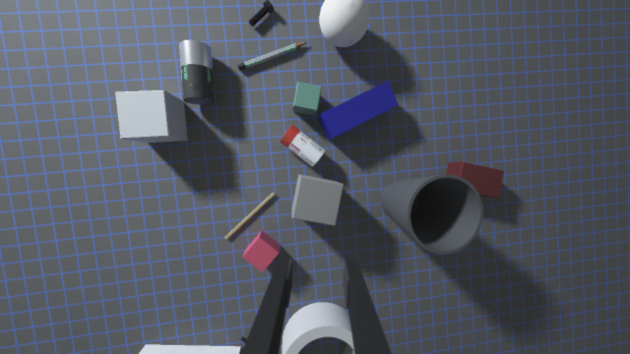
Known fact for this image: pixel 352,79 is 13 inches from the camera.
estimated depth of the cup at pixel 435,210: 12 inches
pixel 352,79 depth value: 13 inches
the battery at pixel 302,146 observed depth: 12 inches
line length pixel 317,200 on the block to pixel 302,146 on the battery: 3 inches
